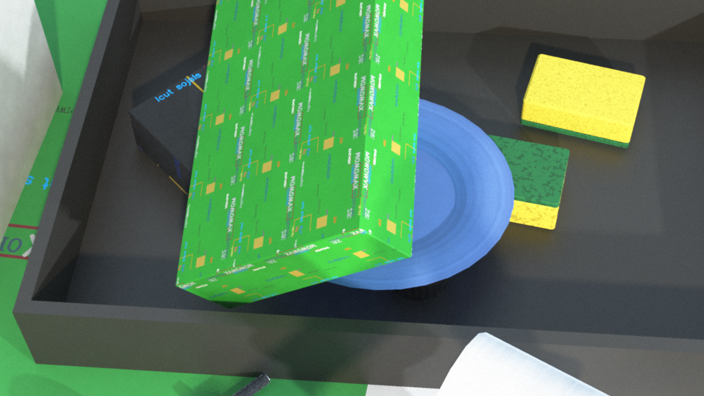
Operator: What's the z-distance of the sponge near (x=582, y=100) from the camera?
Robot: Somewhere near 104.4 centimeters.
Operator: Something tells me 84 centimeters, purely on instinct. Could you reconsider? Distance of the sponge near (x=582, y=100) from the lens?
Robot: It's about 104.4 centimeters away.
